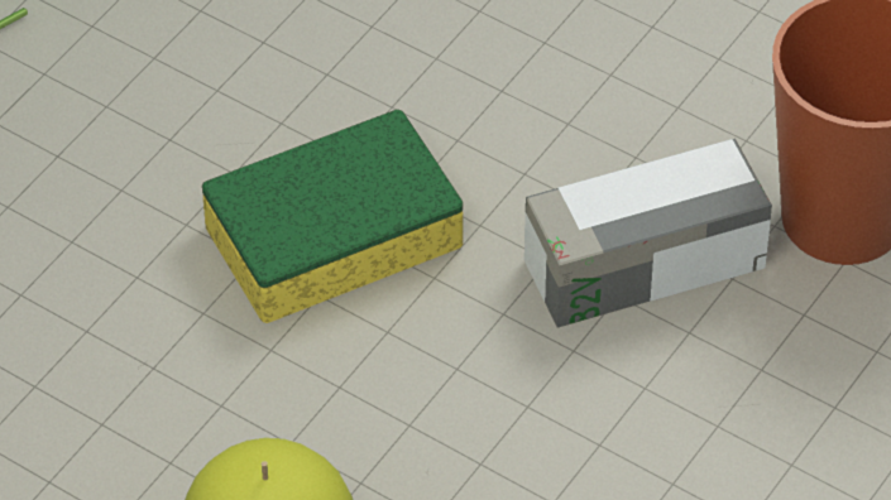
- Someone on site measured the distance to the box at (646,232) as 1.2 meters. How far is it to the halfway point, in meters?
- That comes to 0.6 meters.
